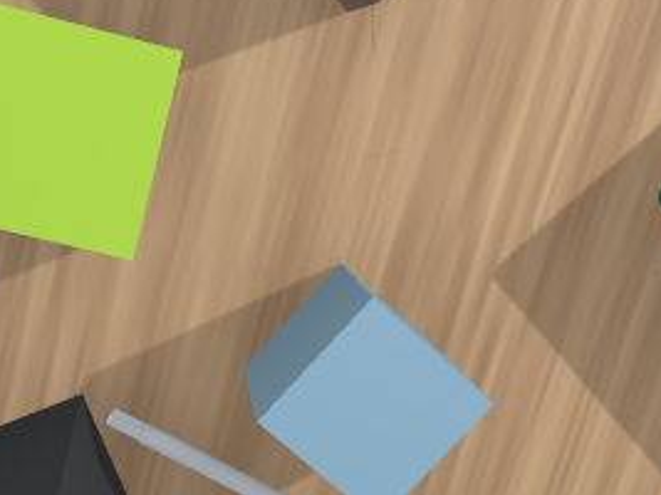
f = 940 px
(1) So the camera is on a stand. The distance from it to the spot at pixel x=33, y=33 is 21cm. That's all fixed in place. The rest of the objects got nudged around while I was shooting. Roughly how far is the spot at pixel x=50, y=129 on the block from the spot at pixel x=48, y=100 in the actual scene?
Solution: 0.7cm
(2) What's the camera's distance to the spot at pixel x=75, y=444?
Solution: 24.6cm
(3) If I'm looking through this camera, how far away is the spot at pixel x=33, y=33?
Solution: 21cm
